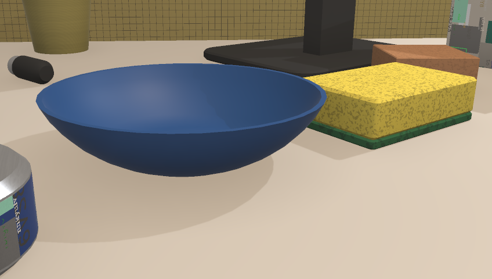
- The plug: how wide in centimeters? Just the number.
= 2.1
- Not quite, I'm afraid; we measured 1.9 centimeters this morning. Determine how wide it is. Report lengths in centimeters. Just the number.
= 1.9
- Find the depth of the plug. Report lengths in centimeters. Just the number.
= 44.6
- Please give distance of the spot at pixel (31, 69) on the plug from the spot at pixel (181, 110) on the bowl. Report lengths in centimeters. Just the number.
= 16.9
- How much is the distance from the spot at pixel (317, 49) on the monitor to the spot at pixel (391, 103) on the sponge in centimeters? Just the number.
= 24.8
